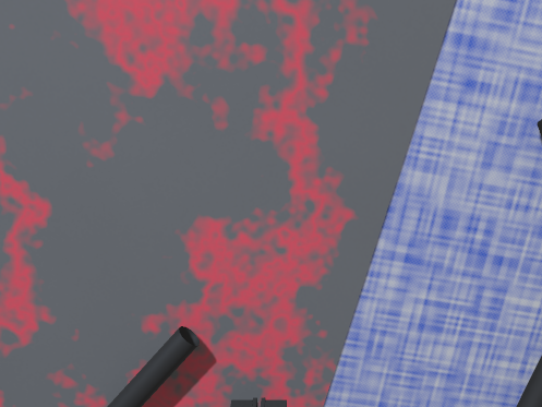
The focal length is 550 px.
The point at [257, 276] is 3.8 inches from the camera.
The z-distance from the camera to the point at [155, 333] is 3.9 inches.
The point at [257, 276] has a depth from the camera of 3.8 inches.
